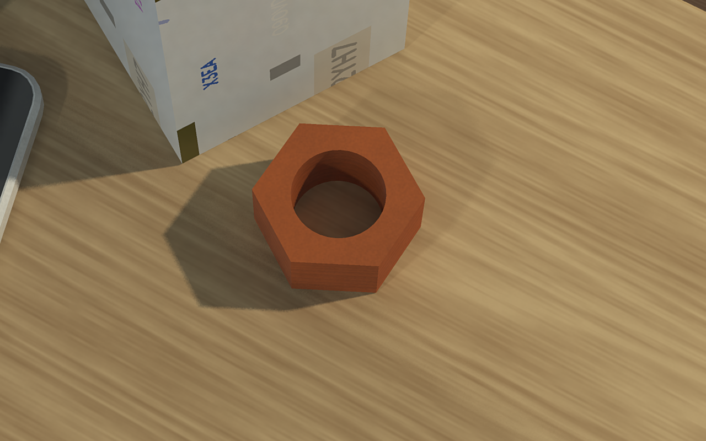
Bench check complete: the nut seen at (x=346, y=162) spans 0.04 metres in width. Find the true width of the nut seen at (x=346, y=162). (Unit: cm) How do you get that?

Actual size ≈ 4.0 cm (given)
There's nothing to calculate: the width is 4.0 cm.
